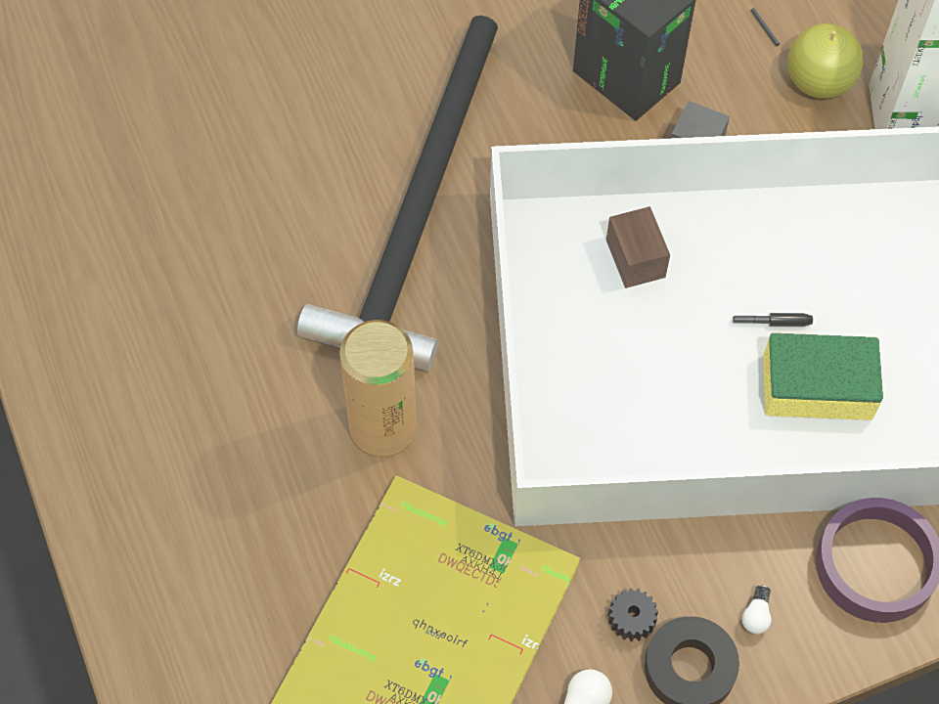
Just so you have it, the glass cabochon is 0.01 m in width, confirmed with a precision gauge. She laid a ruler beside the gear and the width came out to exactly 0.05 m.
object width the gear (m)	0.05
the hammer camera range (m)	2.02
